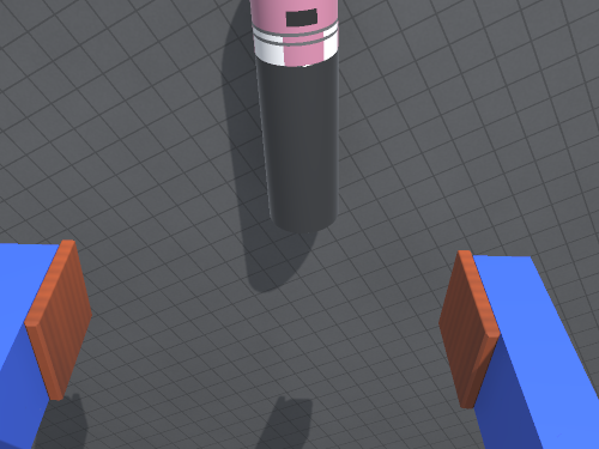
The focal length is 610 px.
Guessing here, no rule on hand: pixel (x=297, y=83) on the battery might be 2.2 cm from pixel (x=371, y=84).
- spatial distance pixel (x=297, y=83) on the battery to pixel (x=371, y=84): 2.8 cm
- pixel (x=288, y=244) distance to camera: 18.1 cm
